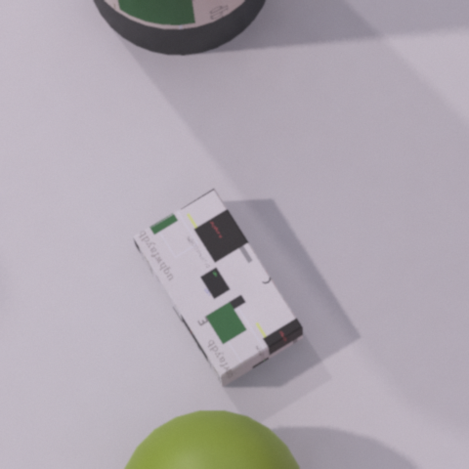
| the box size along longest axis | 0.078 metres |
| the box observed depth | 1.177 metres |
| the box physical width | 0.044 metres |
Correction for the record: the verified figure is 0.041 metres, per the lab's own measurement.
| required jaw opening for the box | 0.041 metres |
